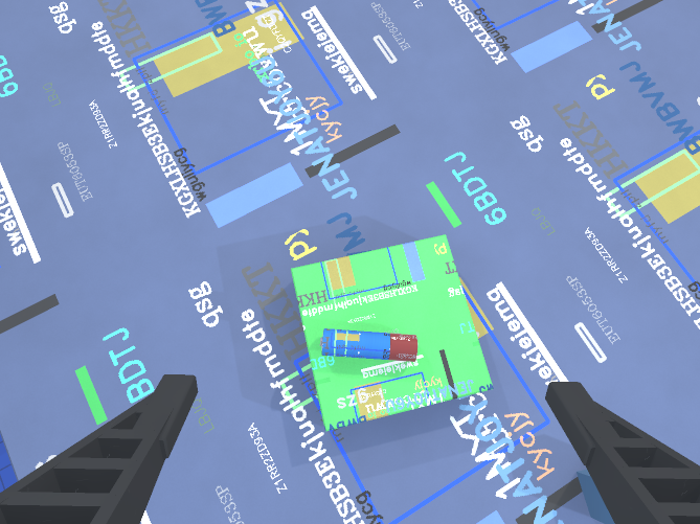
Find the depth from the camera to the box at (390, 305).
25.6 centimetres.
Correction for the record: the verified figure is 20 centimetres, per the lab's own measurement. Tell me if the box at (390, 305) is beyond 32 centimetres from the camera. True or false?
False.
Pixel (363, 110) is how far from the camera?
25.1 centimetres.
